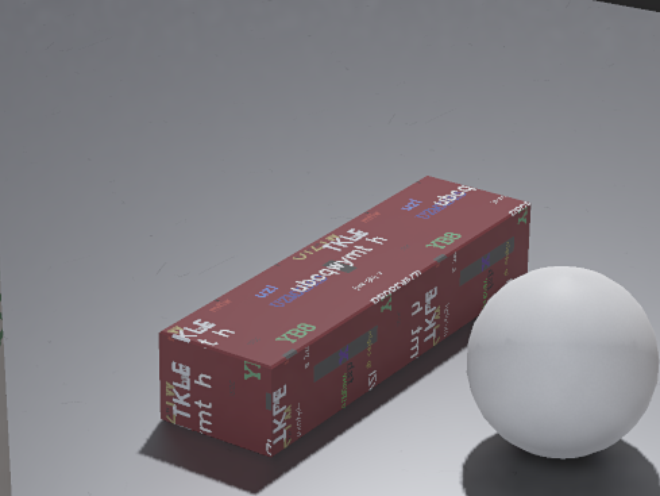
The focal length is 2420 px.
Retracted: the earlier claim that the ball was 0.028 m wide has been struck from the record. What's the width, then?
0.065 m
